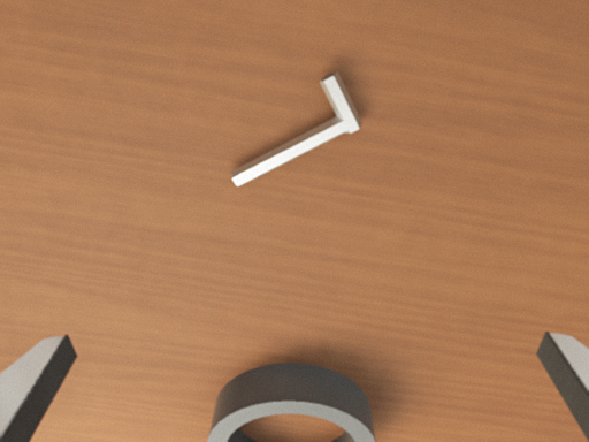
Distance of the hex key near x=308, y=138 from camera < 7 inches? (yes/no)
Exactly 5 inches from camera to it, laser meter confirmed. yes
